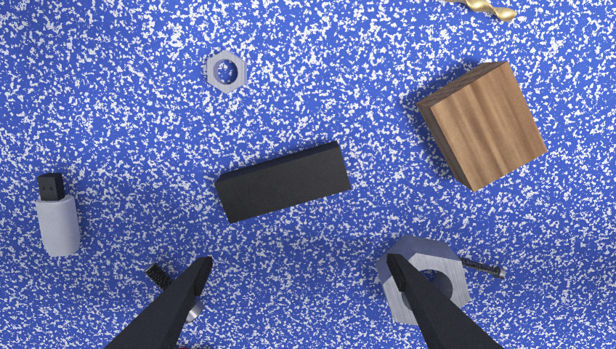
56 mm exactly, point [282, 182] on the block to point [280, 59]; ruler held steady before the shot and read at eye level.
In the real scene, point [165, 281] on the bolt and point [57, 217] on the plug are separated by 59 mm, point to point.
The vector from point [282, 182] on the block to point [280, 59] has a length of 56 mm.
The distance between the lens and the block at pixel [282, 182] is 164 mm.
